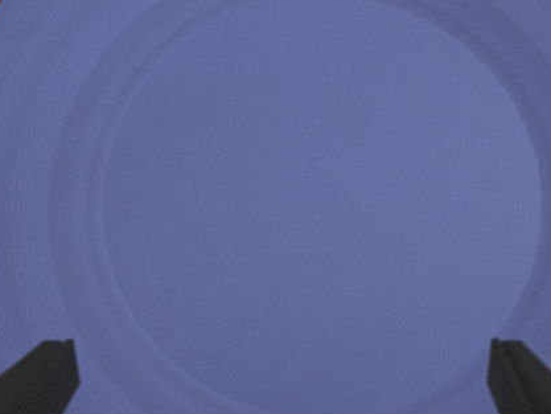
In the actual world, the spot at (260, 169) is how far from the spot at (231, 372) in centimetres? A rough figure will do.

roughly 6 cm

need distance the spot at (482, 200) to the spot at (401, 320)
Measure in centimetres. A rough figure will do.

roughly 5 cm

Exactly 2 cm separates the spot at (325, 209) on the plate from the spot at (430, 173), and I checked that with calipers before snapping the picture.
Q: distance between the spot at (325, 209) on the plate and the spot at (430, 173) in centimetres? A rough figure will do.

2 cm

